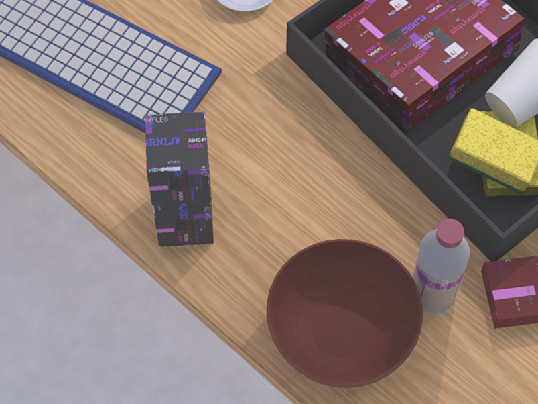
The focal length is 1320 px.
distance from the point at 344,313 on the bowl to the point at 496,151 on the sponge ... 27 centimetres
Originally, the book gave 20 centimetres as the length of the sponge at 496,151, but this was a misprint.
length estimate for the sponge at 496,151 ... 10 centimetres
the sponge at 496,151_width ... 7 centimetres
